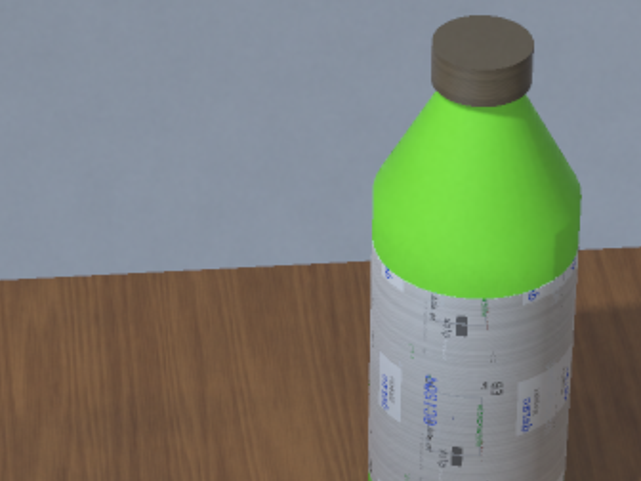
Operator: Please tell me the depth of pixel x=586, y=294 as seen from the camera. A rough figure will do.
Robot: 118 centimeters
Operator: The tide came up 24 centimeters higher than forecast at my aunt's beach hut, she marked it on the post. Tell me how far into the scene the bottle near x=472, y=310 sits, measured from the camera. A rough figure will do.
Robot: 101 centimeters
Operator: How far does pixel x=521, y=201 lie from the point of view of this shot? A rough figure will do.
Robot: 100 centimeters
